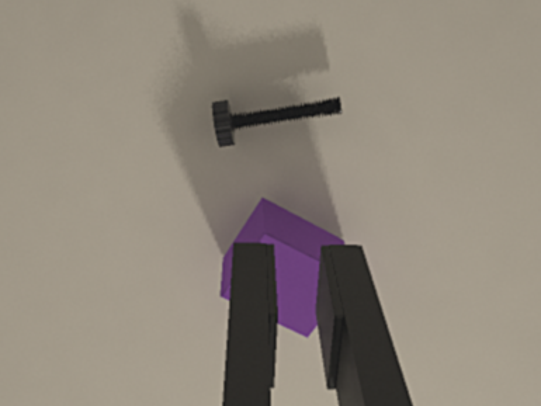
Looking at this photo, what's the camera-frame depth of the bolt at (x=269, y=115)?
15.3 cm

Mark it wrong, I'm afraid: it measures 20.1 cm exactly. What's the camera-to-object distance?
20.1 cm

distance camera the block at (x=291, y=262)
20.5 cm

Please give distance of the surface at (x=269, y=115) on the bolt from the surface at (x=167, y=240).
6.8 cm

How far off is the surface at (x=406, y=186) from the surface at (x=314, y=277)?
5.2 cm

